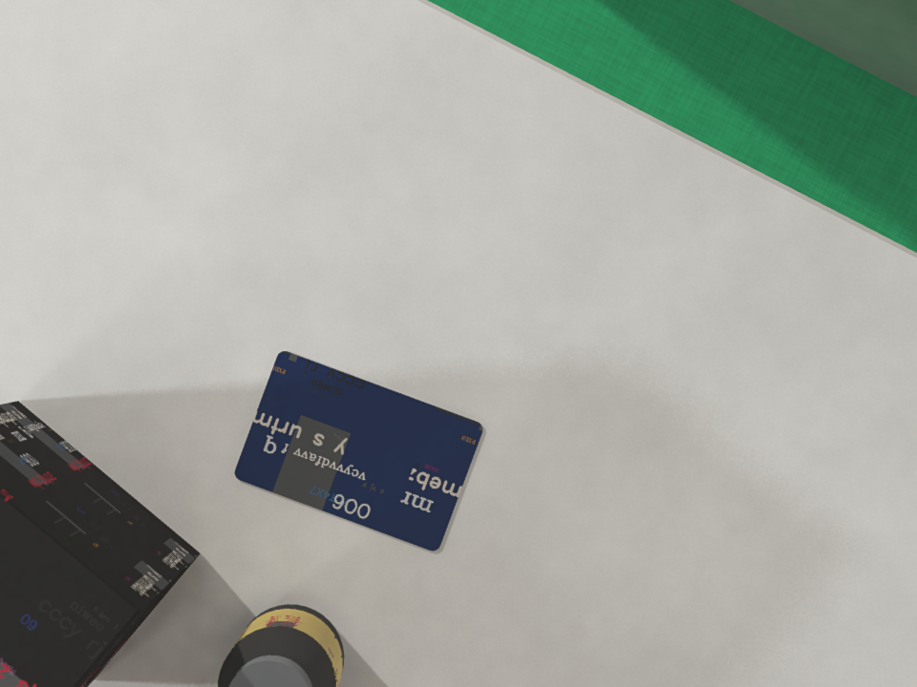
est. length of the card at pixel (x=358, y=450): 85 millimeters
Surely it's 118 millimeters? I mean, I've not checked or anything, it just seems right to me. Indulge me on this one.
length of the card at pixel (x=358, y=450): 85 millimeters
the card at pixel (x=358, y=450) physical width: 54 millimeters
